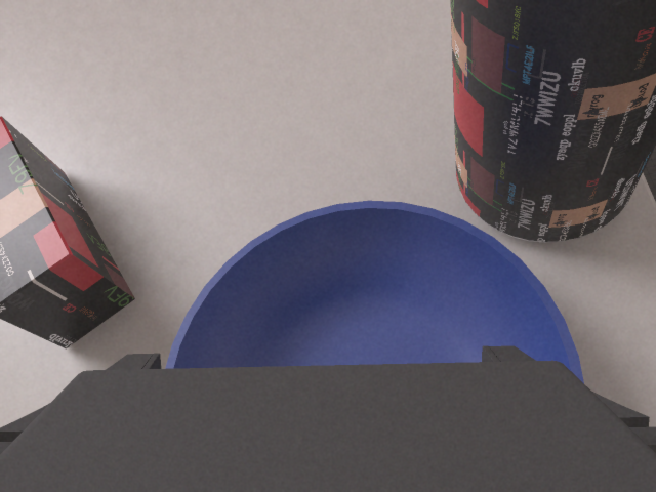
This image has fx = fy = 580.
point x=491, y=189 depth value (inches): 7.7
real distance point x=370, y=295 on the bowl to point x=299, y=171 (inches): 2.8
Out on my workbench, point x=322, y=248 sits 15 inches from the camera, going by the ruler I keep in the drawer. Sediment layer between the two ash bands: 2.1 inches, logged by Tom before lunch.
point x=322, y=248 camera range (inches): 15
